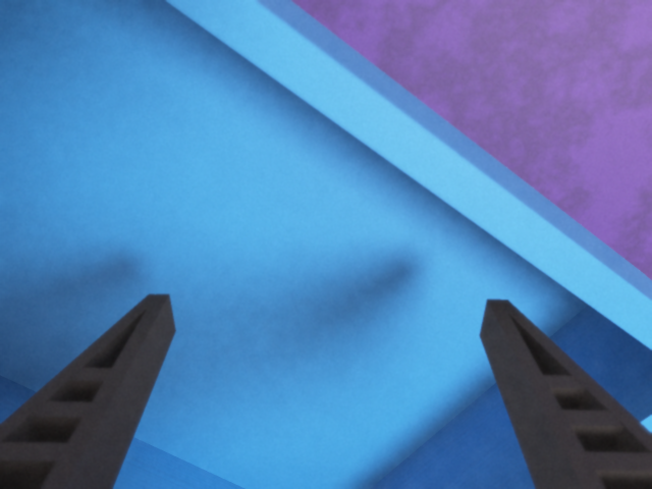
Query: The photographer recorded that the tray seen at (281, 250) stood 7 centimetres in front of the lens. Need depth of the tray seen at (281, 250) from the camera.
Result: 7 centimetres.
